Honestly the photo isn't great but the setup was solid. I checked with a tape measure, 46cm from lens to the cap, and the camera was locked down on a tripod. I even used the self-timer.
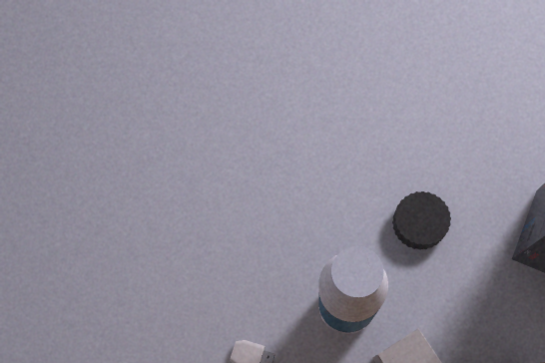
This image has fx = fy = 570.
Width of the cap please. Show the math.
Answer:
Depth ≈ 46.0 cm (your figure)
Endpoints: (397, 206), (445, 234)
Span in pixels = √((445 - 397)² + (234 - 206)²) = 56 px
True span = depth · span in pixels / focal length = 46.0 · 56 / 570 = 4.5 cm
